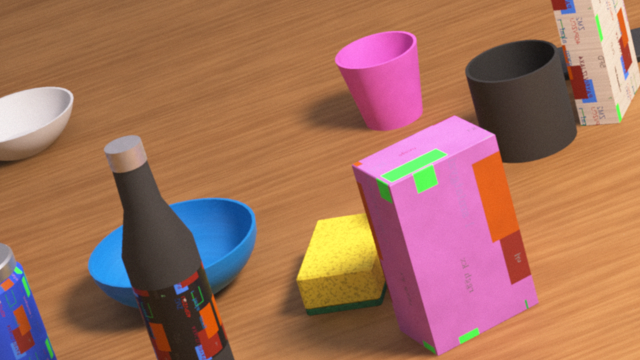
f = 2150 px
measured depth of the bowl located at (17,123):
2.39 m
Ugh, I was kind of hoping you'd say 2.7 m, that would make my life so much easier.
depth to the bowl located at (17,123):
2.39 m
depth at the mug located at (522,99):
1.96 m
